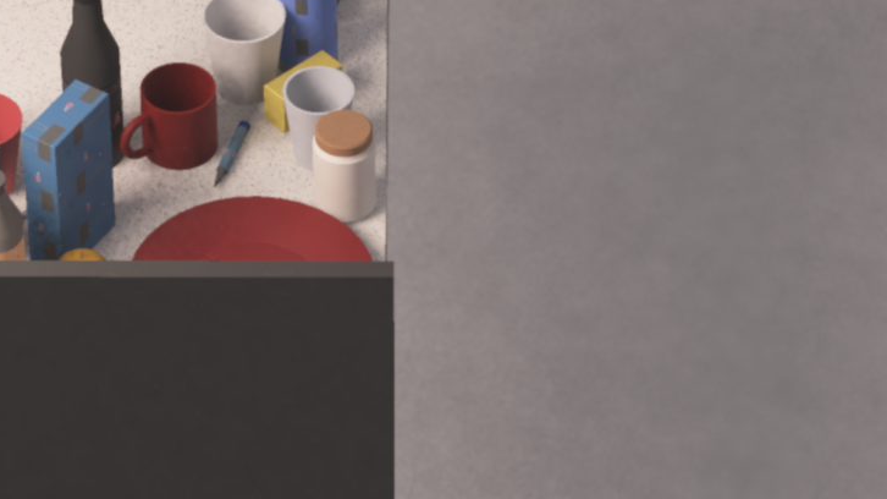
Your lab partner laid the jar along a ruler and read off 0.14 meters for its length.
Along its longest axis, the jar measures 0.14 meters.
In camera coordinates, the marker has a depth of 6.62 meters.
